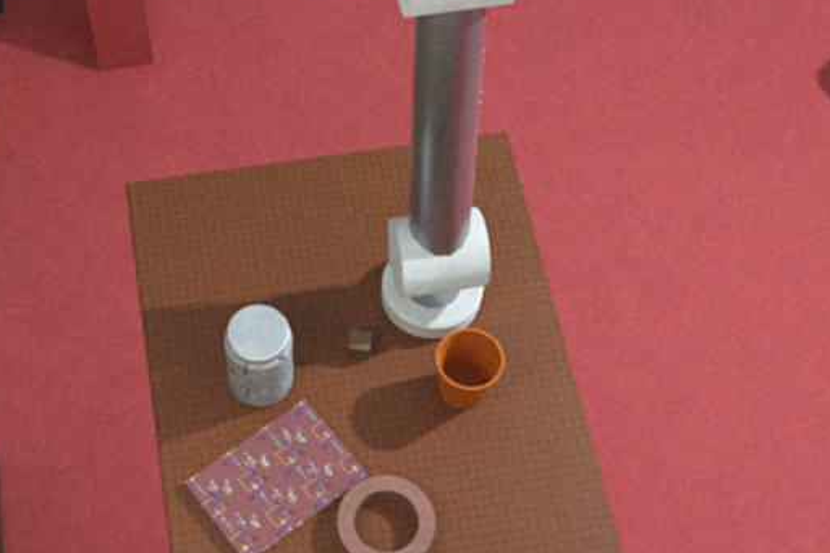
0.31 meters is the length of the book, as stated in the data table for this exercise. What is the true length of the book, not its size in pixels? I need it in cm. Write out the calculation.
Physical size = 31.0 cm (your figure)
So the length is 31.0 cm.
